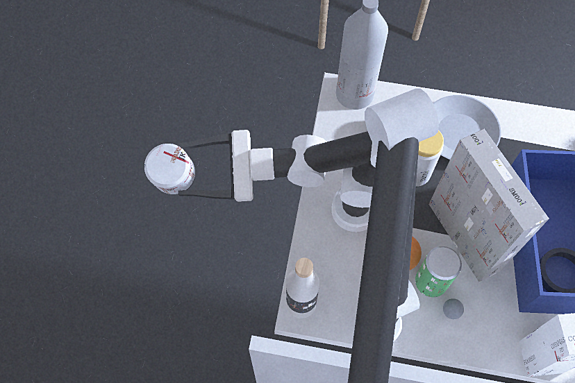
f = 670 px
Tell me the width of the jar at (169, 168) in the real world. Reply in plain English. The jar at (169, 168) measures 105 mm across.
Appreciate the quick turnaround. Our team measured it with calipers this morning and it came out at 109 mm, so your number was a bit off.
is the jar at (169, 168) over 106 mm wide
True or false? true
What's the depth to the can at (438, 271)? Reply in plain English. The camera depth at the can at (438, 271) is 1276 mm.
